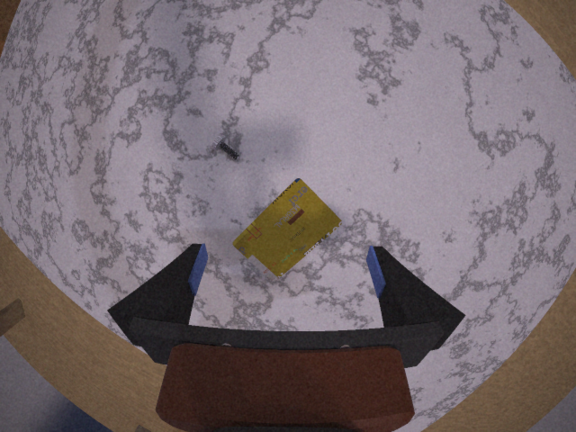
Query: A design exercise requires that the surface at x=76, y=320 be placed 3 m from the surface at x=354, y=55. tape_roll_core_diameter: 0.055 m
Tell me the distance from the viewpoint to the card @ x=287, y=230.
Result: approx. 0.226 m
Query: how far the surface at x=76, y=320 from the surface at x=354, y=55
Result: approx. 2.445 m
